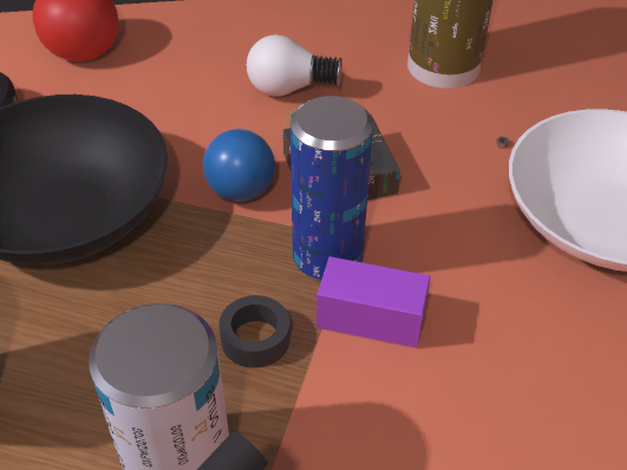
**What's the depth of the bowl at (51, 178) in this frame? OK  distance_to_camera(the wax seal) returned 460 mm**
about 693 mm

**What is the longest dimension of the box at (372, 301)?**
about 73 mm

